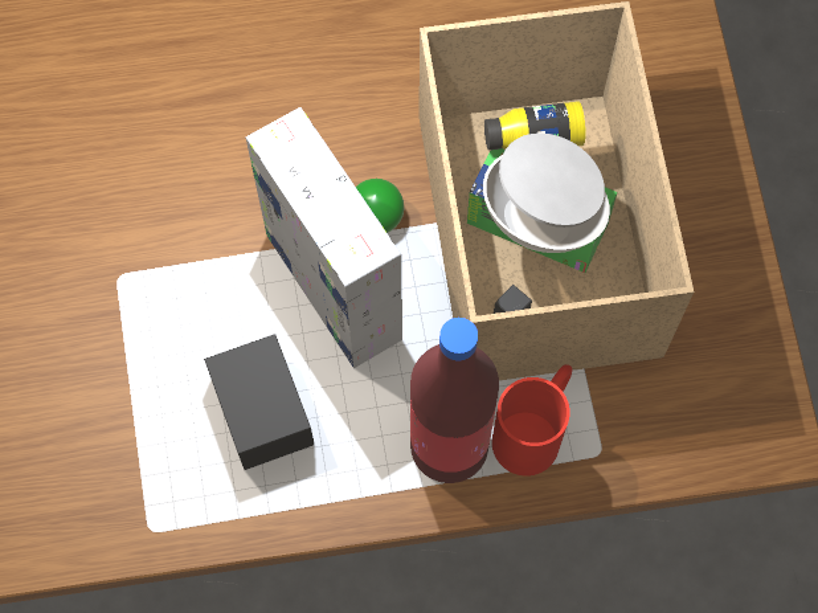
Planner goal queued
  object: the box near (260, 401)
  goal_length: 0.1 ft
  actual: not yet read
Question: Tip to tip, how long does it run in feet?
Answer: 0.4 ft

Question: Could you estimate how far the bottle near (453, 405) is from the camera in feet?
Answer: 4.1 ft

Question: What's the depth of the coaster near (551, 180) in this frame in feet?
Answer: 4.7 ft

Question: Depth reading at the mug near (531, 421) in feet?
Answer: 4.8 ft

